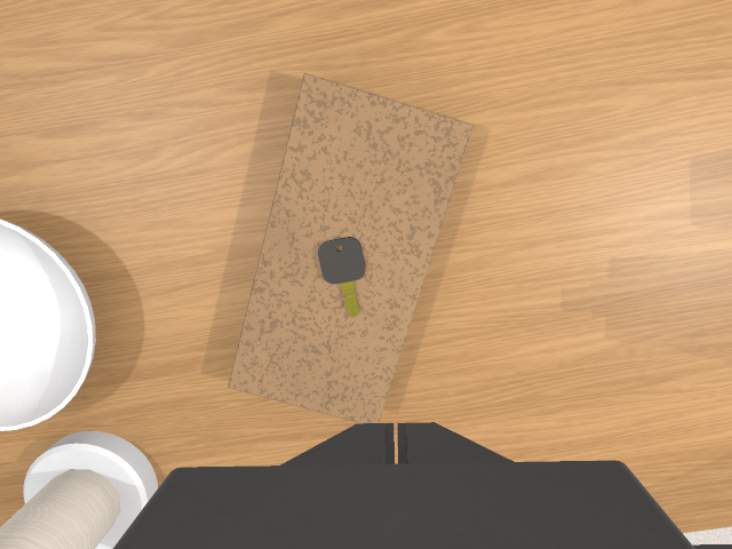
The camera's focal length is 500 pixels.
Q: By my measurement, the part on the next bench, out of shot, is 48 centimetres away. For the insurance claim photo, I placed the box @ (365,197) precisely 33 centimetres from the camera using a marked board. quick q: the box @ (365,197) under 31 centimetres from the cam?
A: no
